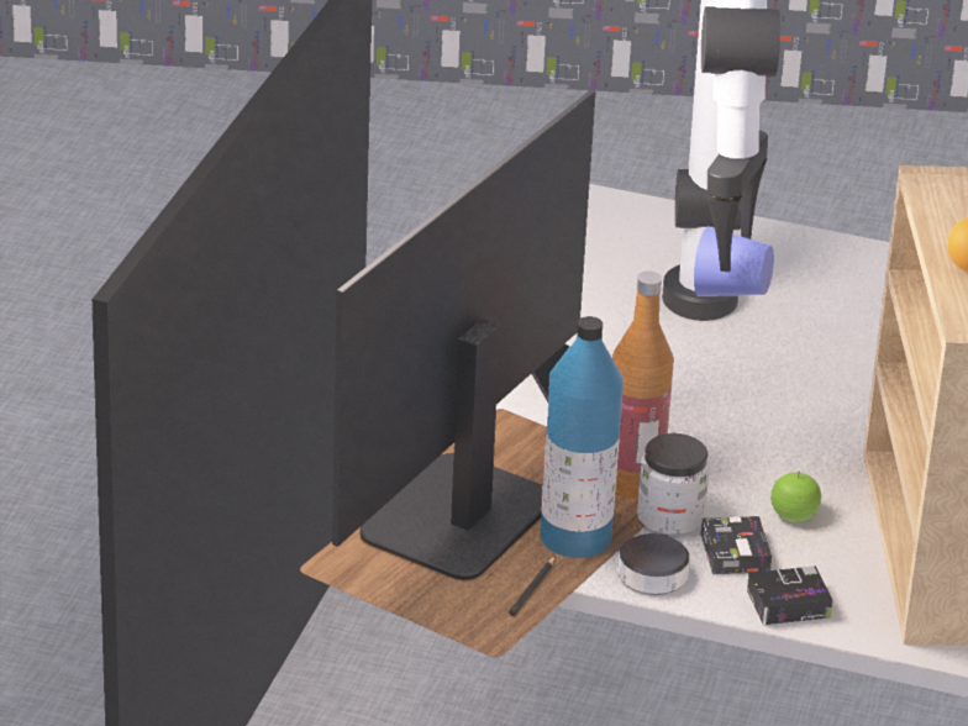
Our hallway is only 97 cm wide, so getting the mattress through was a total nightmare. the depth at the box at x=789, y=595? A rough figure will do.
About 397 cm
